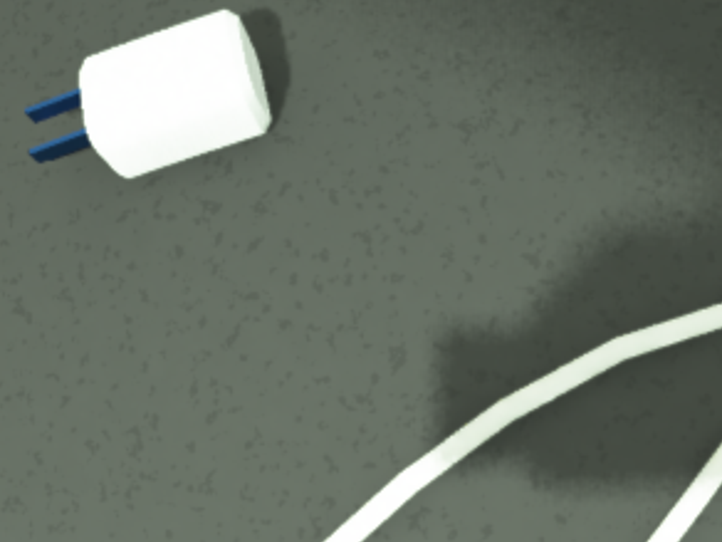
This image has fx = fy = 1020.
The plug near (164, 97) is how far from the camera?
25 cm
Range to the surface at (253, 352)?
26 cm
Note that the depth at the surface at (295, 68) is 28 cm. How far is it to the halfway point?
14 cm
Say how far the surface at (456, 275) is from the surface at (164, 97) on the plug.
9 cm
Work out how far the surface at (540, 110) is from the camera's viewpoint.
26 cm
